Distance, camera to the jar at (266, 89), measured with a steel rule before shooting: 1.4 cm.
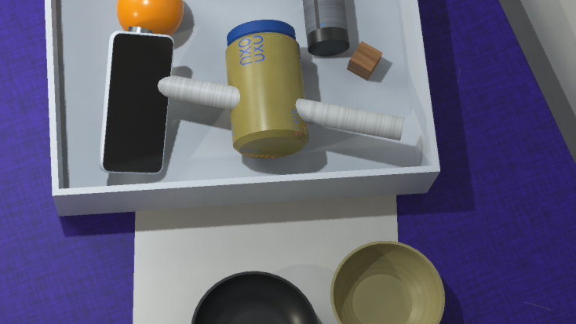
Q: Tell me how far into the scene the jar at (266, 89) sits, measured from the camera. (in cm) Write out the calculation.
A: 1.4 cm can't be right, so I'll go by the picture.
Physical size: about 6.8 cm
Edges: (240, 91), (303, 85)
Apparent size = sqrt((303 - 240)^2 + (91 - 85)^2) = 63 px
Focal length: about 1290 px
Depth = focal length * physical size / apparent size = 1290 * 6.8 / 63 = 139.2 cm
